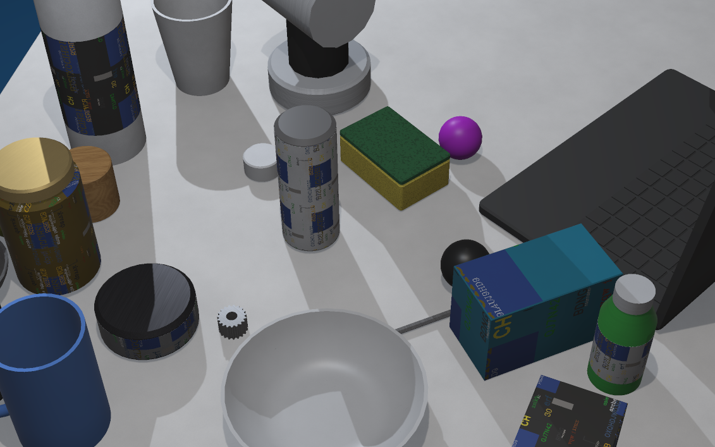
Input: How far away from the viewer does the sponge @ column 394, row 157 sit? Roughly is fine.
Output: ~104 cm.
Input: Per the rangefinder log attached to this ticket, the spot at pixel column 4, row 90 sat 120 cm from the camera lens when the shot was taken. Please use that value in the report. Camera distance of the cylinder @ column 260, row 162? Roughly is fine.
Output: ~108 cm.
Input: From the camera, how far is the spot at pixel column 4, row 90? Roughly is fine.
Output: 120 cm.
